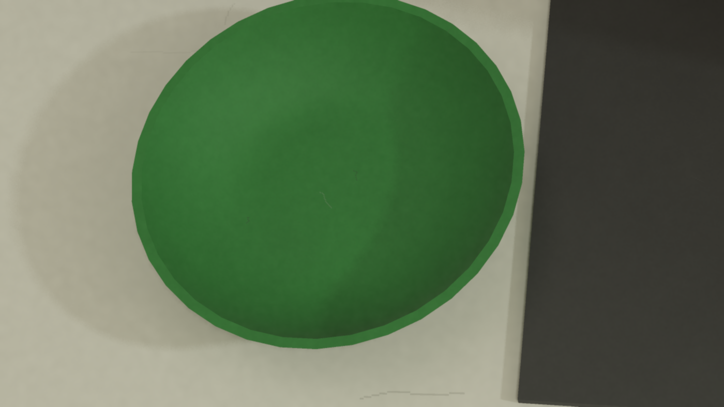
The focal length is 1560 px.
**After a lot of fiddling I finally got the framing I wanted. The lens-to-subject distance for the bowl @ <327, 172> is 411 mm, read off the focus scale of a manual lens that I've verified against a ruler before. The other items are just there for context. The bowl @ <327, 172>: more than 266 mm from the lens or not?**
Yes

